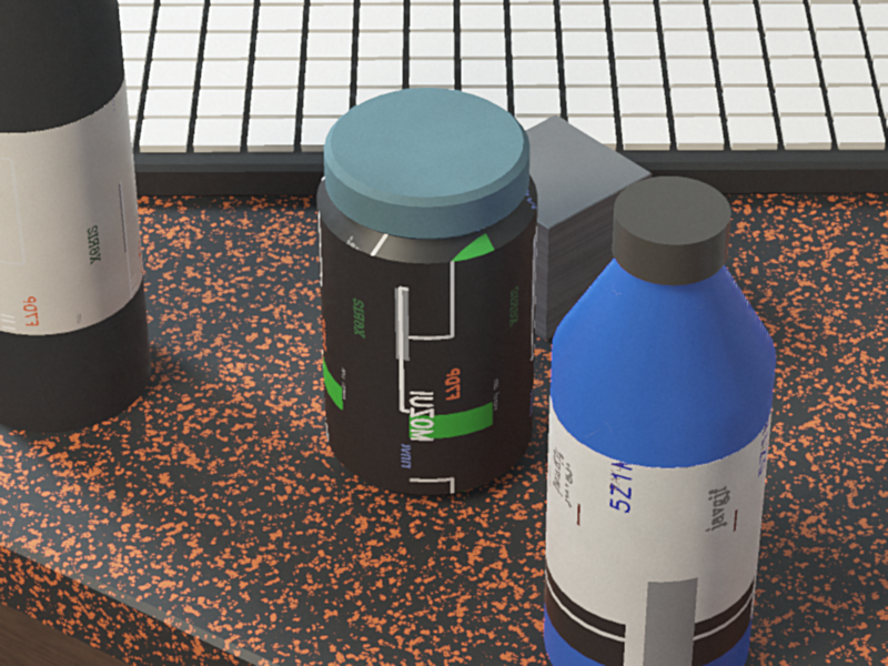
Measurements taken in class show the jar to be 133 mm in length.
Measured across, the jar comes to 68 mm.
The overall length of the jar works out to 133 mm.
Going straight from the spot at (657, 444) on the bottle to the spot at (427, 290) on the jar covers 112 mm.
